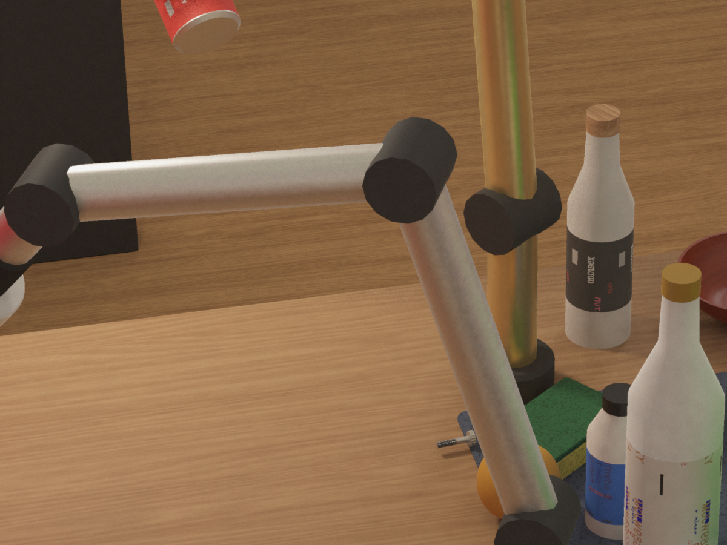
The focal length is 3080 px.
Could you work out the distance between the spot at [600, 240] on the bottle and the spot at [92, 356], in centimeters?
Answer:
47
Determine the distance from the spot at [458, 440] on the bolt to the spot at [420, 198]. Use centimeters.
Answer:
49
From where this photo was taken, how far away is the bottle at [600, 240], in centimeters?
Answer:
274
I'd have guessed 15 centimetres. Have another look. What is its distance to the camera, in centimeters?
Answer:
274
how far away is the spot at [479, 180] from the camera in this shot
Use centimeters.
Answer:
431
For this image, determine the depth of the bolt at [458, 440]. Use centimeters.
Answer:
267
